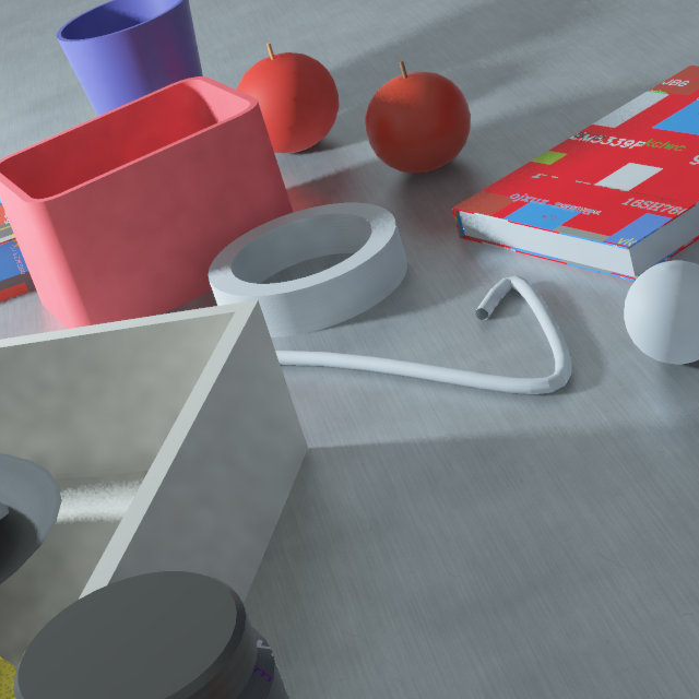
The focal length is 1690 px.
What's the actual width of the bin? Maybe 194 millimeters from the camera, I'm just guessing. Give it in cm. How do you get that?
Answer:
Depth ≈ 92.6 cm
Edge pixels: (25, 260), (273, 152)
Span in the image = √((273 − 25)² + (260 − 152)²) = 270 px
Physical span = depth × span in the image ÷ focal length = 92.6 × 270 ÷ 1690 = 14.8 cm
